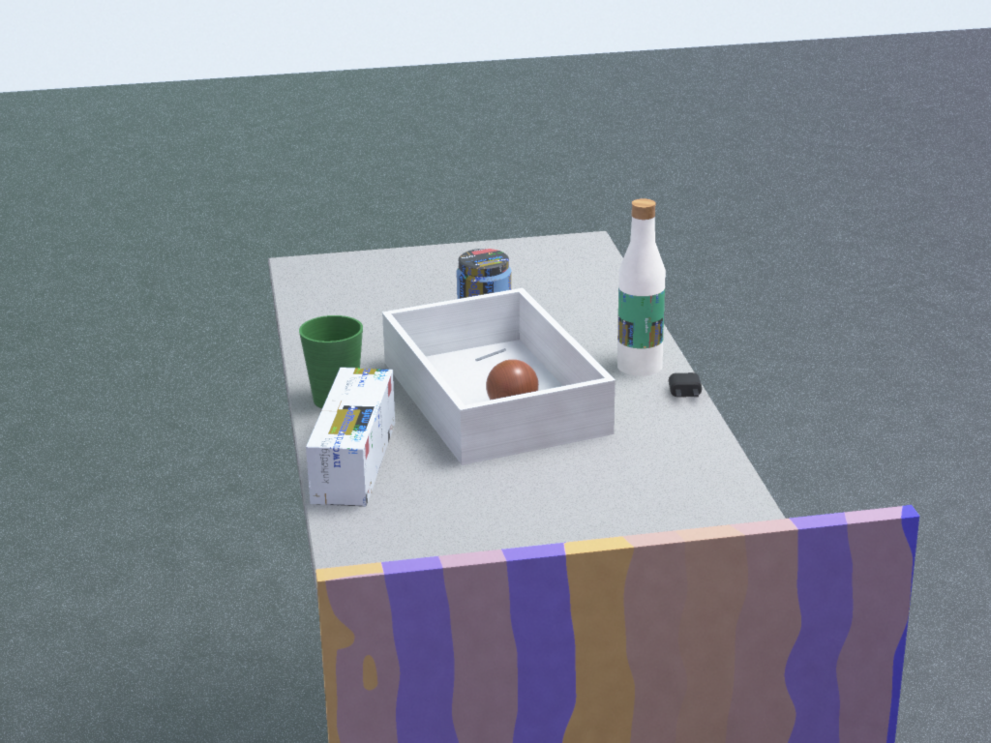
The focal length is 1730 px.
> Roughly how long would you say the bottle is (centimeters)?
24
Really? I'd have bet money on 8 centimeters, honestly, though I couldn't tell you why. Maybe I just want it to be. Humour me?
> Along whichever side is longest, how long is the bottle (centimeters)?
24
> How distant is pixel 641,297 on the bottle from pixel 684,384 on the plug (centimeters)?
13
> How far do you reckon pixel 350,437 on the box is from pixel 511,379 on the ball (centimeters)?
26
